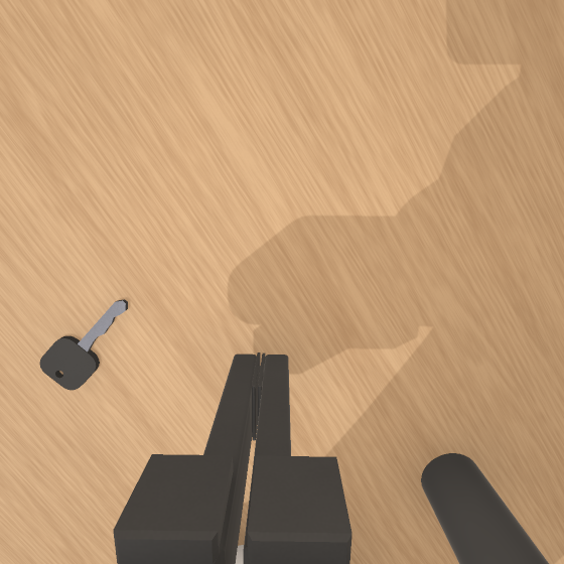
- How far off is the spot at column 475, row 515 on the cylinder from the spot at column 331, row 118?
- 18cm.
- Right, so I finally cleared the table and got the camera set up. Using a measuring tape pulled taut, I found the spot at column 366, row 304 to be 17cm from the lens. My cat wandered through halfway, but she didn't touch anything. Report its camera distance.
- 17cm.
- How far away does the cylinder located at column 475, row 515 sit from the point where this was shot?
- 15.3cm.
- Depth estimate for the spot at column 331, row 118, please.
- 15.2cm.
